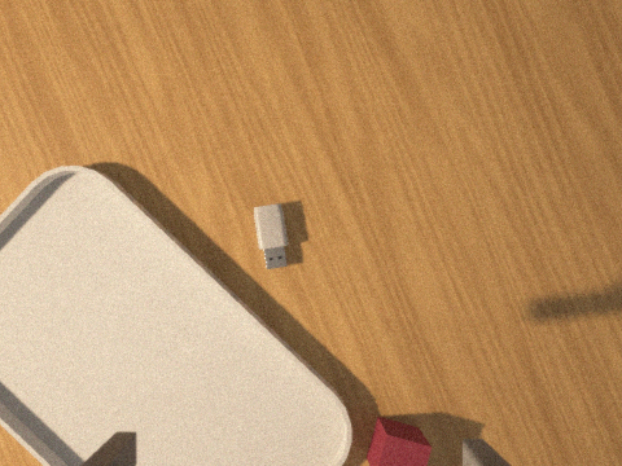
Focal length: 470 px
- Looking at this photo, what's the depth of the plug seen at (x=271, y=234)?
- The plug seen at (x=271, y=234) sits about 270 mm away.
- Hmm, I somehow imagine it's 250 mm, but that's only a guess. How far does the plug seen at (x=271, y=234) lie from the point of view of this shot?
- 270 mm from the camera.
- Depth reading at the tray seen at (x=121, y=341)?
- 273 mm from the camera.
